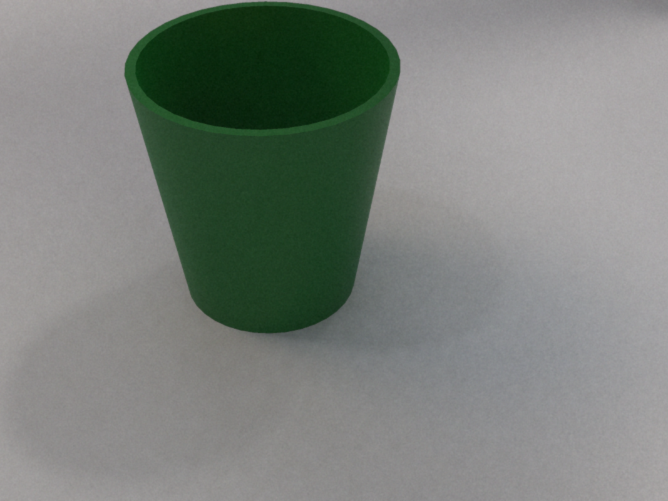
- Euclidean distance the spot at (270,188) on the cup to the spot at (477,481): 95 millimetres
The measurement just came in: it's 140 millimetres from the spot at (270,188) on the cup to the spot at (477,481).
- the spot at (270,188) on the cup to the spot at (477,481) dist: 140 millimetres
